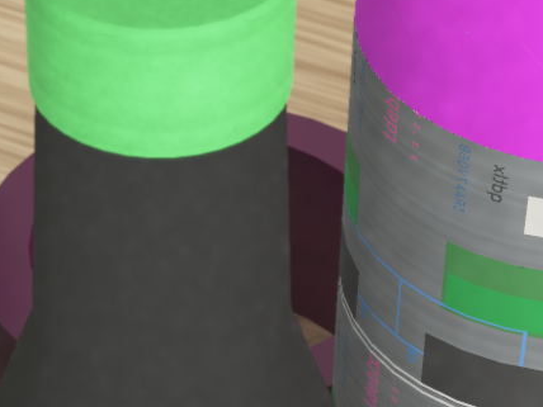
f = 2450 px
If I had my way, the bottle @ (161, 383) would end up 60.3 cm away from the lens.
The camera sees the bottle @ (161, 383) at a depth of 28.7 cm.
